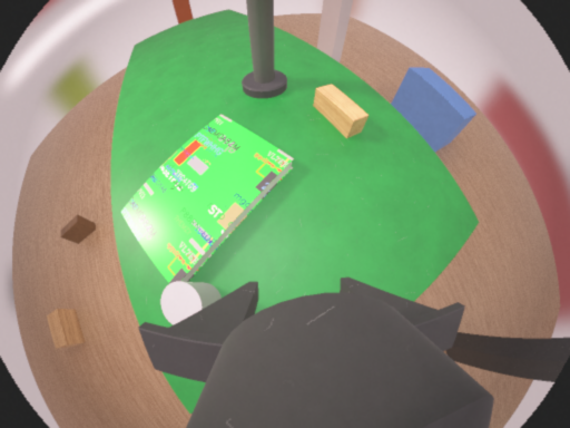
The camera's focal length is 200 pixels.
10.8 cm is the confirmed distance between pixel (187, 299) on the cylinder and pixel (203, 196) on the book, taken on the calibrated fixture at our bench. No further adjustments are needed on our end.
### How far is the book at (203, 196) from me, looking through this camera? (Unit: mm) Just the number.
197

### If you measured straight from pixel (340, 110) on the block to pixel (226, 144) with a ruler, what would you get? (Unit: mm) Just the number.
151

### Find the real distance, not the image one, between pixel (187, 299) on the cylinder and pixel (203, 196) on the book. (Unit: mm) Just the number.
108

